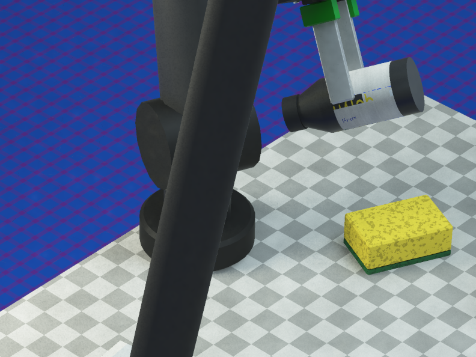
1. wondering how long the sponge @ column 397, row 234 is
0.1 m
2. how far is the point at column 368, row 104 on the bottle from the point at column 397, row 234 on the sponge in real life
0.43 m
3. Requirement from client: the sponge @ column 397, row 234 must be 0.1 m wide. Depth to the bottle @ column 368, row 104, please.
2.13 m
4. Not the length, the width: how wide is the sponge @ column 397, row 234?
0.07 m
